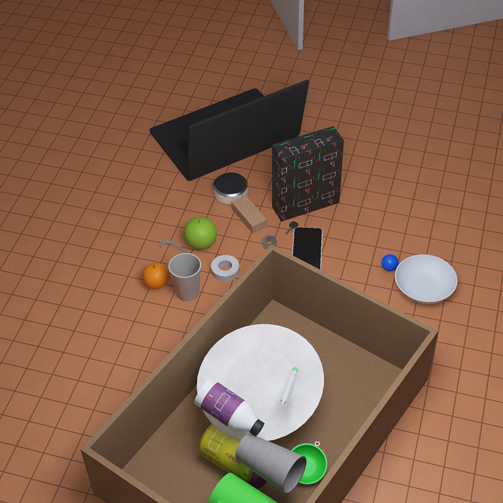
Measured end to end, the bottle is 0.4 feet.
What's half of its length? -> 0.2 feet.
